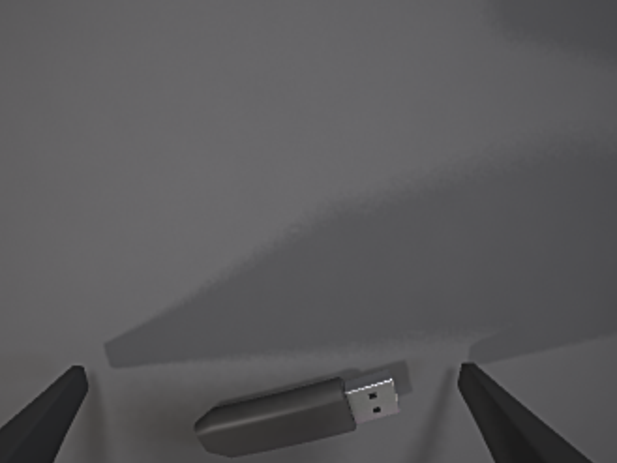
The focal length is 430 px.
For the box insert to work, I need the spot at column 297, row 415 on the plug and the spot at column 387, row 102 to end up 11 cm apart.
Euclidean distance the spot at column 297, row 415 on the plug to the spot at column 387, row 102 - 7 cm
